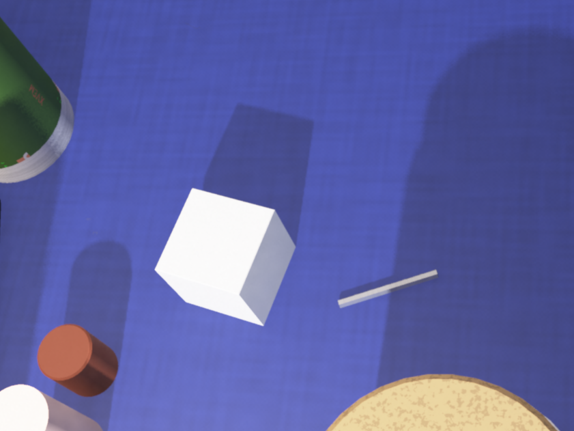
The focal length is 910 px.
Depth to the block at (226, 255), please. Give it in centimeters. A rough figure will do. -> about 39 cm
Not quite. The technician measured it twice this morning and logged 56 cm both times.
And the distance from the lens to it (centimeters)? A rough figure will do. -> 56 cm
